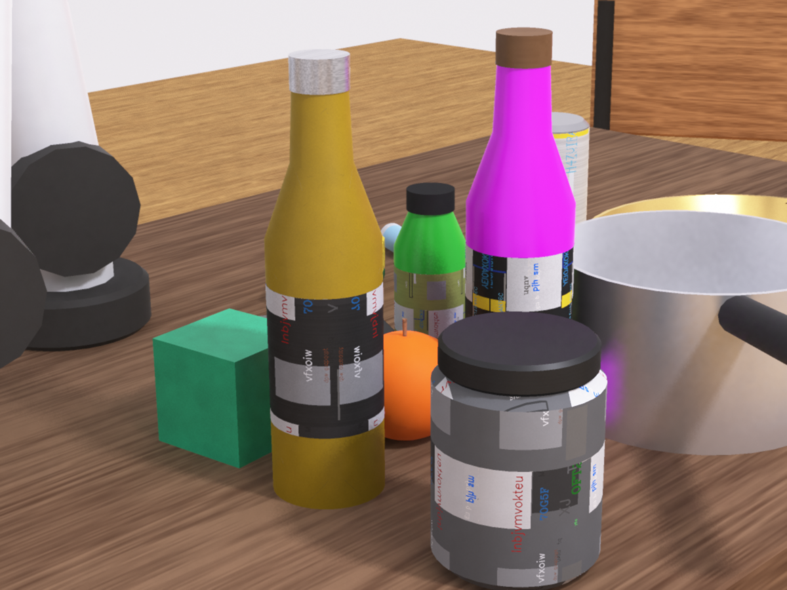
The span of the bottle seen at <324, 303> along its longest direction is 0.235 meters.
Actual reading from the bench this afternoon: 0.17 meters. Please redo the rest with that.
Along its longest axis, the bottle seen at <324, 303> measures 0.17 meters.
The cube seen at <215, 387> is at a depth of 0.59 meters.
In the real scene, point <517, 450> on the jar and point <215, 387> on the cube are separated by 0.156 meters, point to point.
